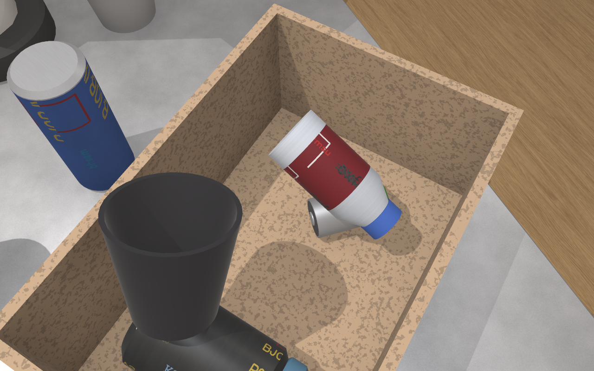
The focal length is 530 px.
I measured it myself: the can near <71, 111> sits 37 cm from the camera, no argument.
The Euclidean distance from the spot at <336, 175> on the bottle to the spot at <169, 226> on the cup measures 12 cm.
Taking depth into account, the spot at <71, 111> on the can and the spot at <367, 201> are 22 cm apart.
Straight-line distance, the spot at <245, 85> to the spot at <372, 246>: 17 cm.
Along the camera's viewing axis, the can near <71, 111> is 37 cm out.
